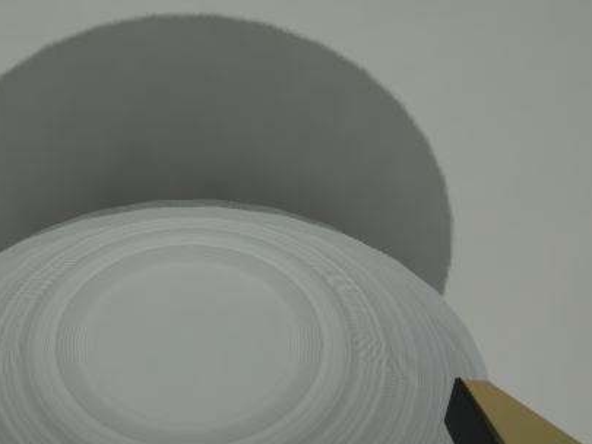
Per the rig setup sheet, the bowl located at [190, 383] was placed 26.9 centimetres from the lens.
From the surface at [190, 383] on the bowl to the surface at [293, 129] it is 13.2 centimetres.
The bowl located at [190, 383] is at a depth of 26.9 centimetres.
